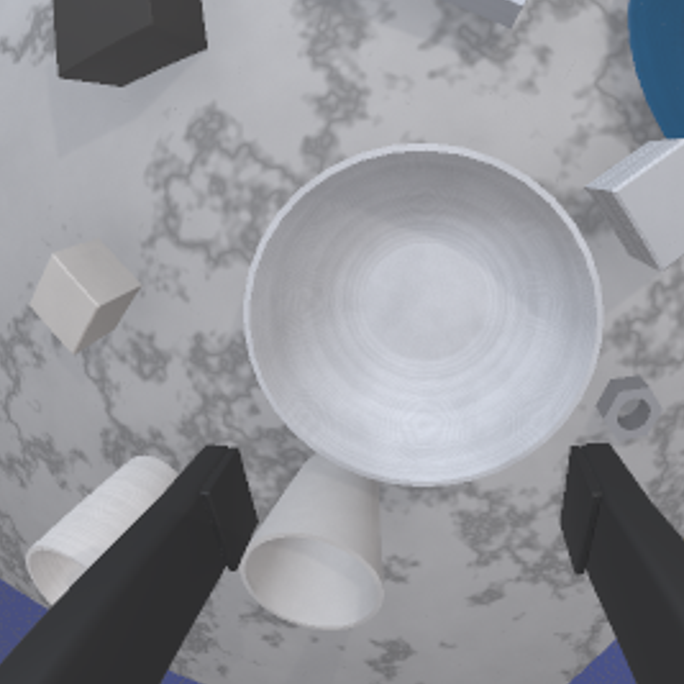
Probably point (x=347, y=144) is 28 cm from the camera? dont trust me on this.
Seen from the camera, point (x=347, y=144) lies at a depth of 23.1 cm.
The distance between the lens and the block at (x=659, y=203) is 16.8 cm.
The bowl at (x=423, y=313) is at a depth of 24.8 cm.
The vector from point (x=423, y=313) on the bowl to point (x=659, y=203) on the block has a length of 12.9 cm.
